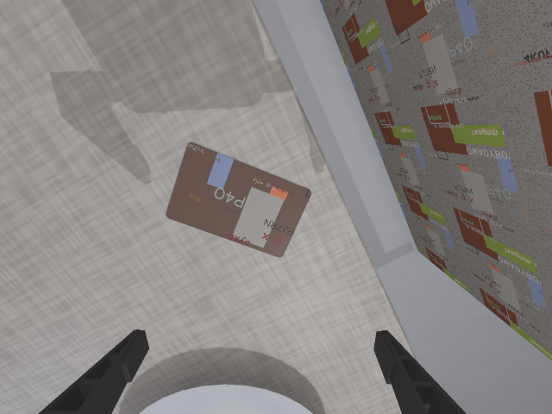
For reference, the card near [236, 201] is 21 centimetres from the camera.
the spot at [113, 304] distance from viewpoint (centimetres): 23
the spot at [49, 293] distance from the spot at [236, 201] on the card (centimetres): 18
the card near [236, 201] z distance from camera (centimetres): 21
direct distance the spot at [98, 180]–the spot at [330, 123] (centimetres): 112
